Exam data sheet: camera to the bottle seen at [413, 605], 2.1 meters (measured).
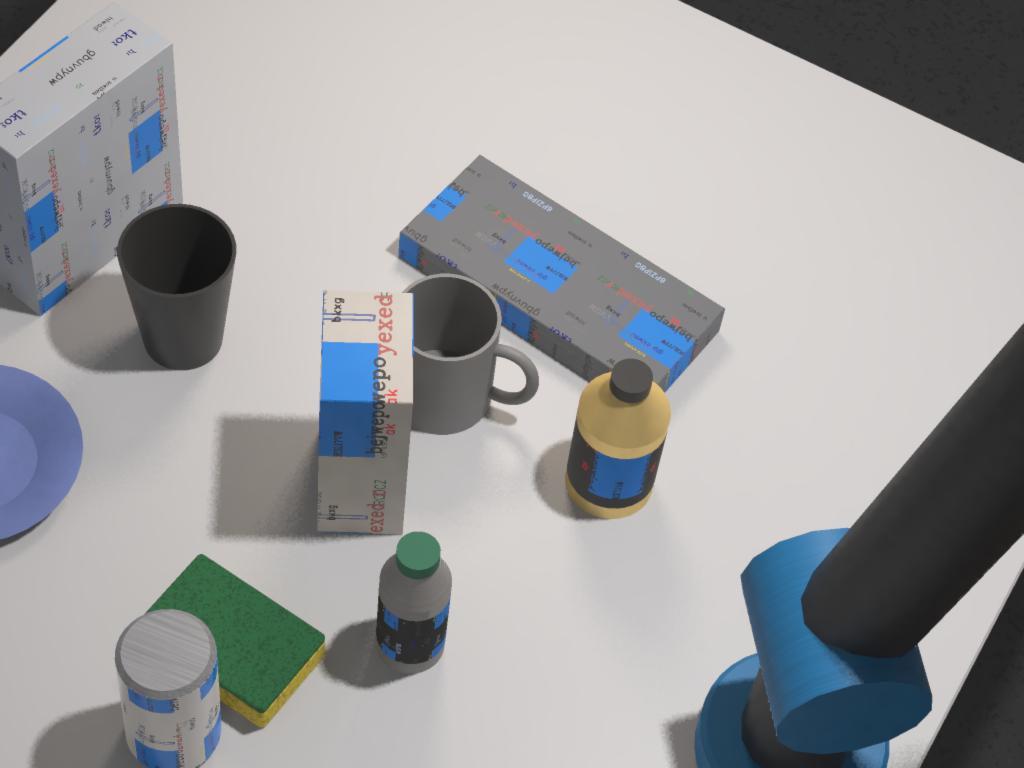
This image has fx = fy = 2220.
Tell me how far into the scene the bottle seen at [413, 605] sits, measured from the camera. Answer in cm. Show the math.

Distance = 210.0 cm (your figure)
No estimate is needed, so the answer is 210.0 cm.
